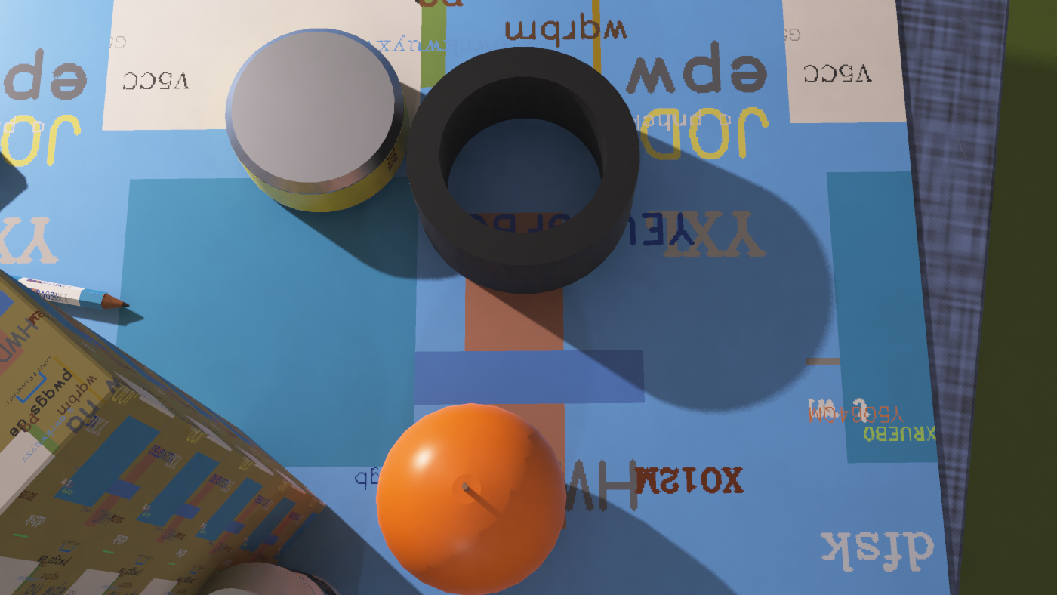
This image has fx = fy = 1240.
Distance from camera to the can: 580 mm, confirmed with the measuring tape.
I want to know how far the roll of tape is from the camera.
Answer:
Roughly 591 mm
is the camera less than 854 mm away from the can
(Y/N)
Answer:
Y
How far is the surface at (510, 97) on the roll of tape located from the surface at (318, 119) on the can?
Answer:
Roughly 91 mm
